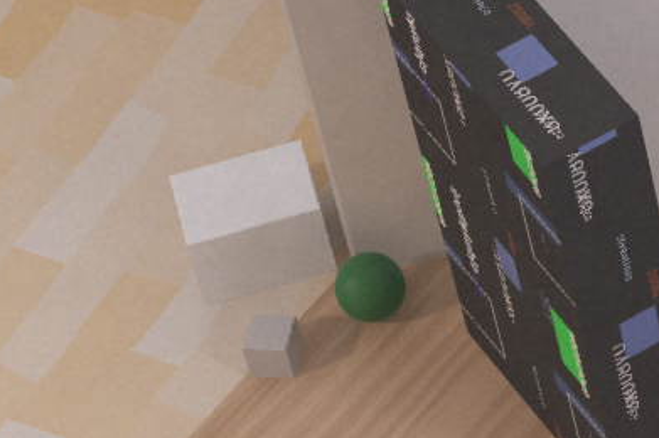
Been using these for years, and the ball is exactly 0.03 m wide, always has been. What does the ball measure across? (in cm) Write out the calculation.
Real size ≈ 3.0 cm (your figure)
So the width is 3.0 cm.
